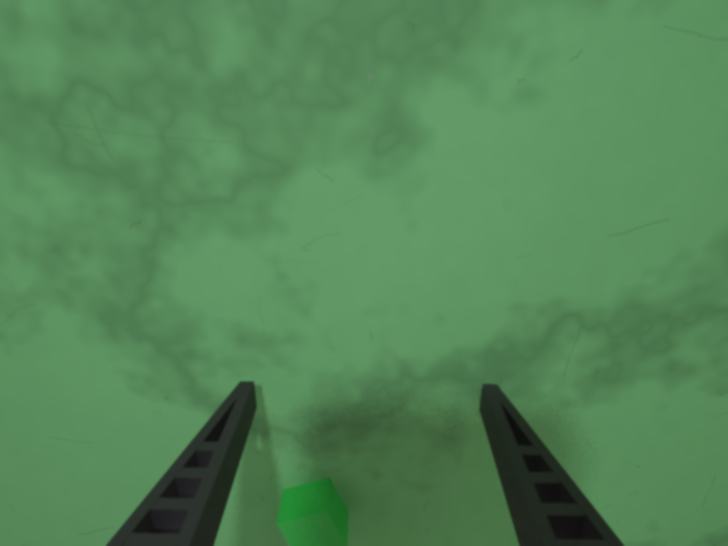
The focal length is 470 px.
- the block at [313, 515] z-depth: 167 mm.
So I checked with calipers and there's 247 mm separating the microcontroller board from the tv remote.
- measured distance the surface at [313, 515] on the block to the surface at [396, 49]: 153 mm.
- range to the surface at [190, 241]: 139 mm.
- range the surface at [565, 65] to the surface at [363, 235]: 68 mm.
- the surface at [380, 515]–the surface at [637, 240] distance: 139 mm.
